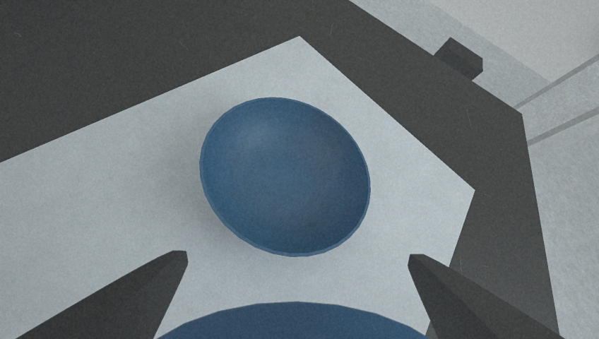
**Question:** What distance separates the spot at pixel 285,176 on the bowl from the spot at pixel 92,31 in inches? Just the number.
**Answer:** 12.2

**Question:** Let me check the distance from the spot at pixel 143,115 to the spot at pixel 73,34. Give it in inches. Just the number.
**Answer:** 5.7

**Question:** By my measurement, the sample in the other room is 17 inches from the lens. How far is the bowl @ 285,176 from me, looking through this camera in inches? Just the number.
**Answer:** 11.2

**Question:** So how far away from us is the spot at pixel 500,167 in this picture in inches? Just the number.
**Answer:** 17.8

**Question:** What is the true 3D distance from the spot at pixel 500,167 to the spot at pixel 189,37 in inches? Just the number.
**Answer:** 23.4

